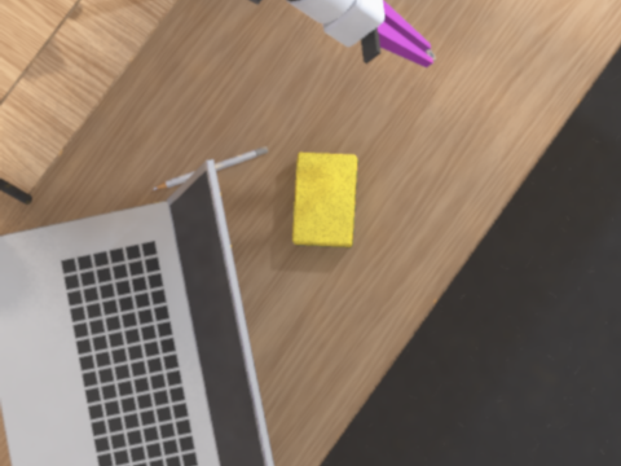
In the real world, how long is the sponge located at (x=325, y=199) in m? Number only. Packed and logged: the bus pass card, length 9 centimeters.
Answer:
0.1
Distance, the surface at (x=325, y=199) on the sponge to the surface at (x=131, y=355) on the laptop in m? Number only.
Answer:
0.29
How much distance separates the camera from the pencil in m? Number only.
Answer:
2.21
